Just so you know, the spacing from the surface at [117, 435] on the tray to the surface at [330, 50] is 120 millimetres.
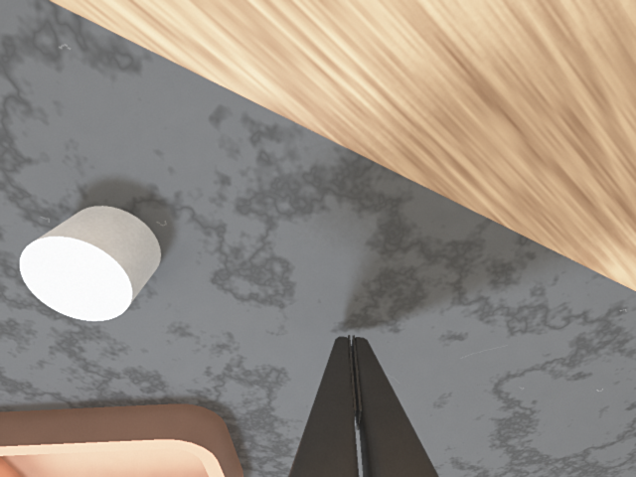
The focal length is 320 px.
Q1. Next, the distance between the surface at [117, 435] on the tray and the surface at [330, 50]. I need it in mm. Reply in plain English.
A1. Straight-line distance, the surface at [117, 435] on the tray to the surface at [330, 50]: 120 millimetres.

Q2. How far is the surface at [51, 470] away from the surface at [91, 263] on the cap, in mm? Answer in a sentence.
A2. In the real scene, the surface at [91, 263] on the cap and the surface at [51, 470] are separated by 119 millimetres, point to point.

